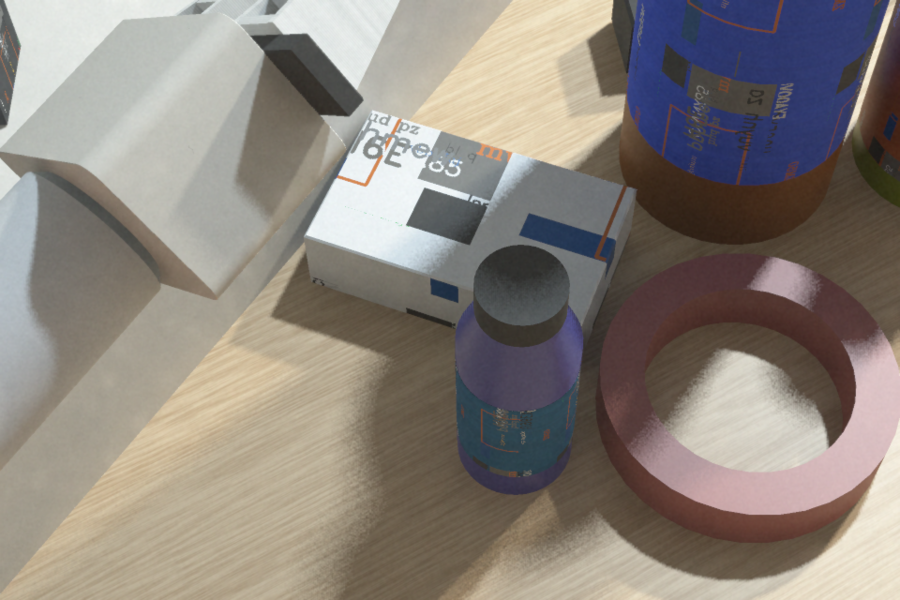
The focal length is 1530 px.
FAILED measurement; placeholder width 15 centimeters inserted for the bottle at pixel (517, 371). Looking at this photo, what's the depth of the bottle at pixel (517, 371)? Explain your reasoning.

True size ≈ 4.1 cm
Endpoints: (456, 369), (579, 369)
Size in the image = 579 - 456 = 123 px
Distance = focal length · true size / size in the image = 1530 · 4.1 / 123 = 51.0 cm
